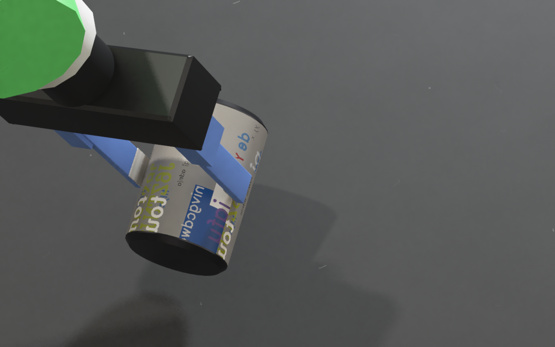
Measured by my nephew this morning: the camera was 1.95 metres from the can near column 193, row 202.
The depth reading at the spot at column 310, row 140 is 2.15 metres.
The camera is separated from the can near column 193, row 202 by 1.95 metres.
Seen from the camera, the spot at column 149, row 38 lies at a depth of 2.23 metres.
